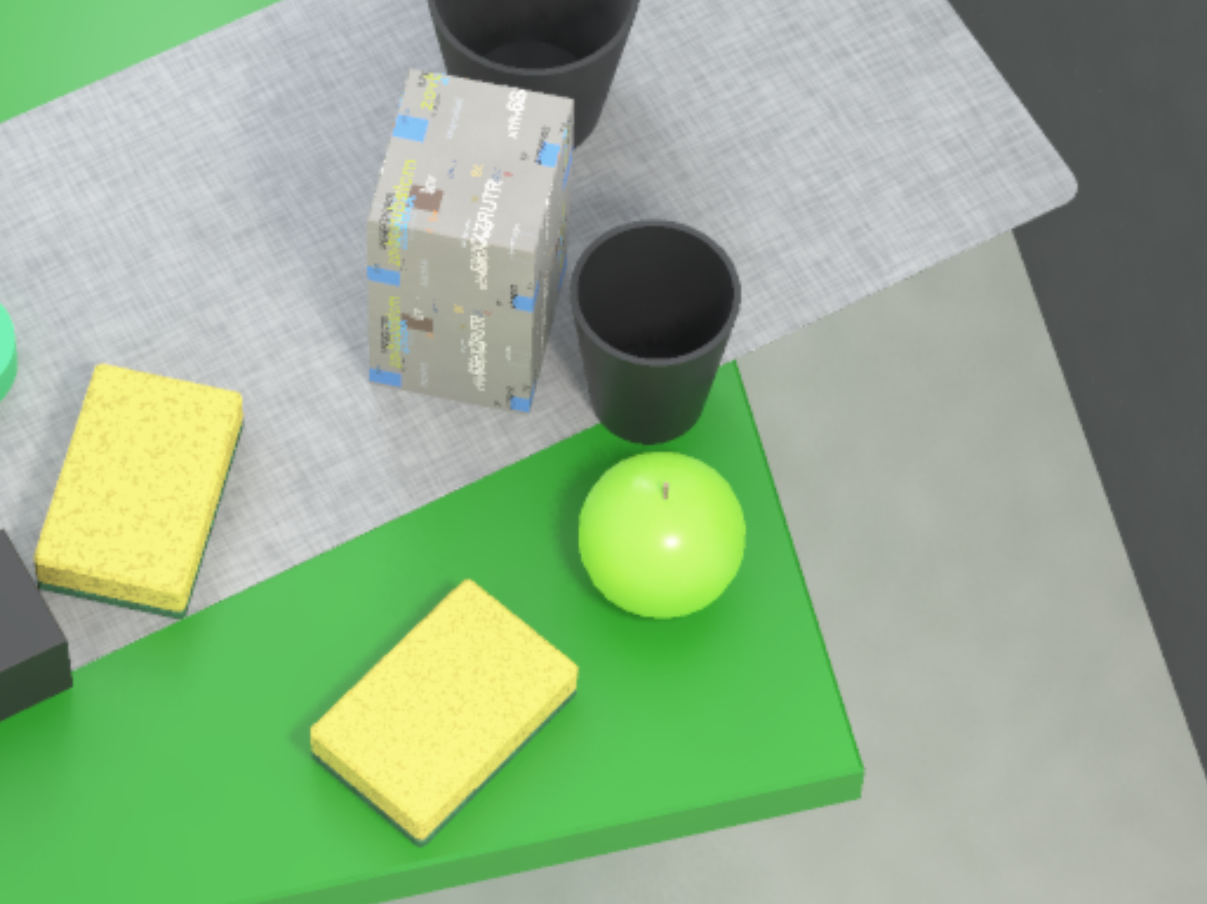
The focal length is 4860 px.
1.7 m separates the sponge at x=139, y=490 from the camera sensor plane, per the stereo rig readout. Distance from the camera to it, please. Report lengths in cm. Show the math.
Distance ≈ 170.0 cm (given)
No estimate is needed, so the answer is 170.0 cm.
